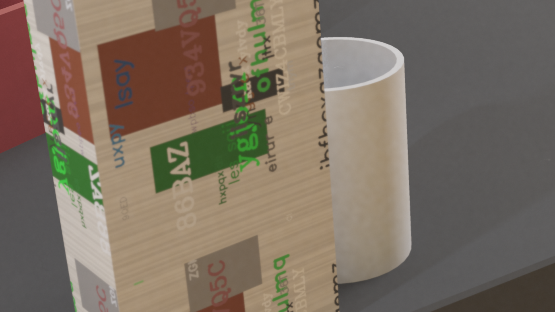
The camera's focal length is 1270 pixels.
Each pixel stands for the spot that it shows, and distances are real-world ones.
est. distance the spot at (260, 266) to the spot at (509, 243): 137mm
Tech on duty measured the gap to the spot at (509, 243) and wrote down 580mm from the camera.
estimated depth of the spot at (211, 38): 449mm
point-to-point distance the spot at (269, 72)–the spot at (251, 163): 35mm
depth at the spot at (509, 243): 580mm
